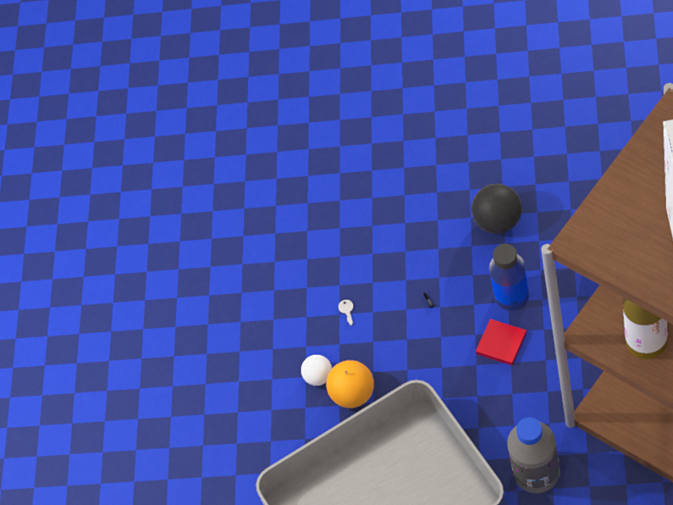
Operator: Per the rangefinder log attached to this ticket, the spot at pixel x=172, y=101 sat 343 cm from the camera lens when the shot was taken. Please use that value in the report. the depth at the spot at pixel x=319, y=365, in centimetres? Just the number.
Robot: 307
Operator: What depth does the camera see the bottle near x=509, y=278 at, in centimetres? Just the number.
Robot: 304
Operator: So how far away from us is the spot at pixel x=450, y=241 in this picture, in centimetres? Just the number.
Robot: 320
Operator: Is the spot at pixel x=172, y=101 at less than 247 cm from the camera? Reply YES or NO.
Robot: NO
